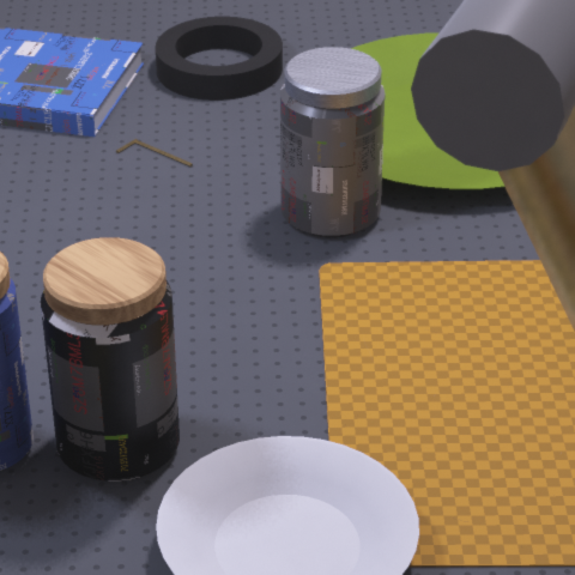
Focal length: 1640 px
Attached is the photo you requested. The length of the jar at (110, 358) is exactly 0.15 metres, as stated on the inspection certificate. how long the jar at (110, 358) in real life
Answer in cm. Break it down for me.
True size = 15.0 cm (your figure)
No estimate is needed, so the answer is 15.0 cm.
